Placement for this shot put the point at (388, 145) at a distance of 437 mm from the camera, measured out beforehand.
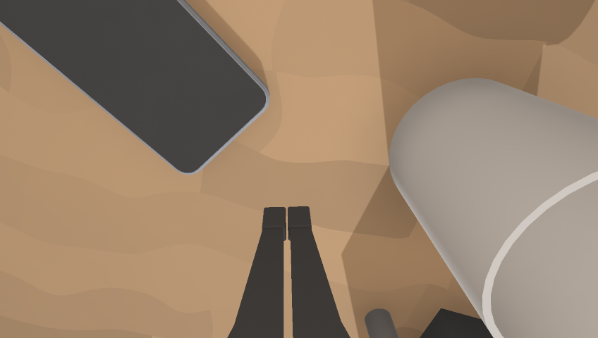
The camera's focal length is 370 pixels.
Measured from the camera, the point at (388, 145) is 437 mm away.
